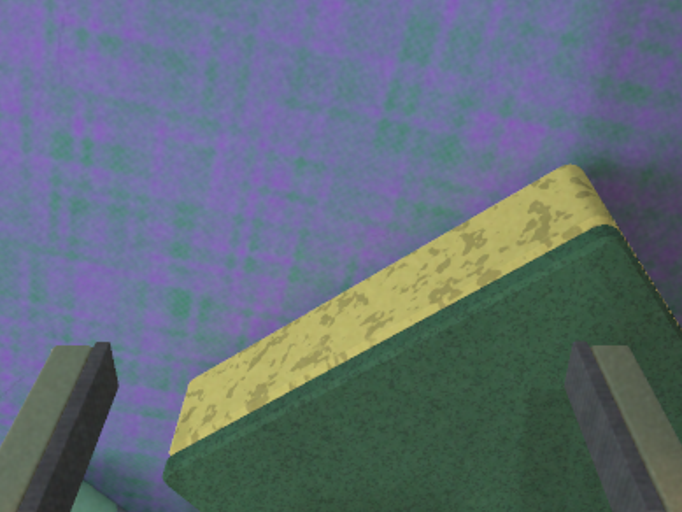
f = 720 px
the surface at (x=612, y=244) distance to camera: 12.7 cm
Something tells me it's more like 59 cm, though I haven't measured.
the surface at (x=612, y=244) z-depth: 12.7 cm
